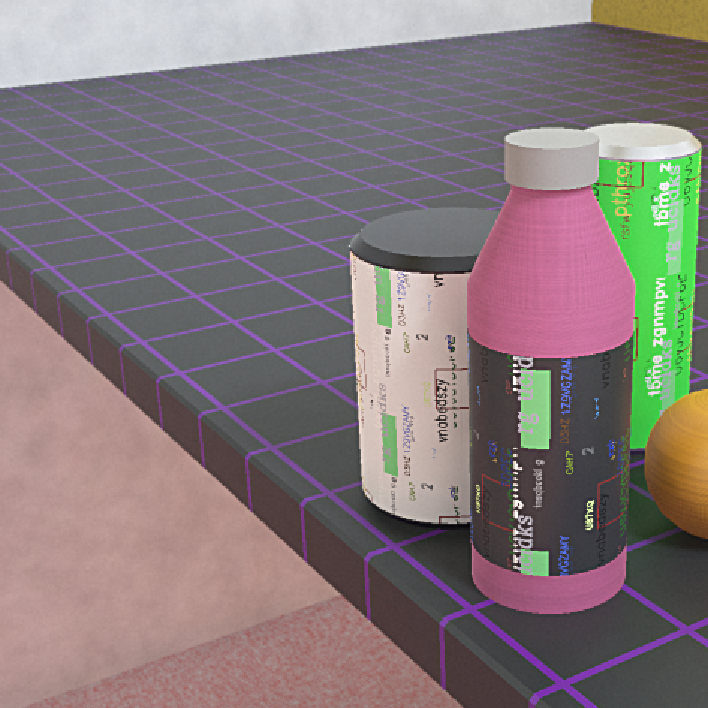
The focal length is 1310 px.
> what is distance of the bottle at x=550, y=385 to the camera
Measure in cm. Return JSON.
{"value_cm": 42}
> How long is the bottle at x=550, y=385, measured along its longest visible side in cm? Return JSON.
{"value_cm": 16}
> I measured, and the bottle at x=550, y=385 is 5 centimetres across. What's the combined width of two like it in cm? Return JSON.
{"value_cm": 10}
